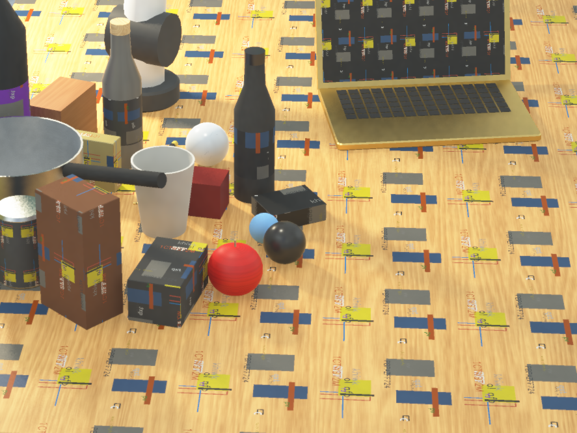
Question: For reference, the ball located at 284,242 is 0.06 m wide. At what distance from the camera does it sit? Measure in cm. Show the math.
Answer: Actual size ≈ 6.0 cm (from the question)
Edges: (265, 233), (303, 252)
Apparent size = √((303 - 265)² + (252 - 233)²) = 42 px
Focal length ≈ 1850 px
Distance = focal length · actual size / apparent size = 1850 · 6.0 / 42 = 264.3 cm
